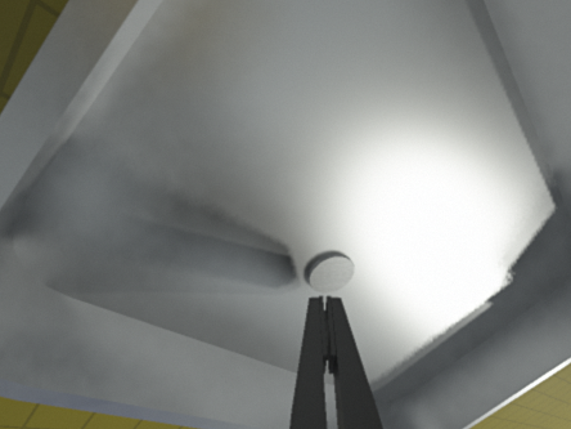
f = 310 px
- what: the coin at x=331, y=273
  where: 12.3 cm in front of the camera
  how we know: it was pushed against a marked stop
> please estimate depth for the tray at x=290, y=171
around 9.7 cm
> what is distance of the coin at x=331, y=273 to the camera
12.3 cm
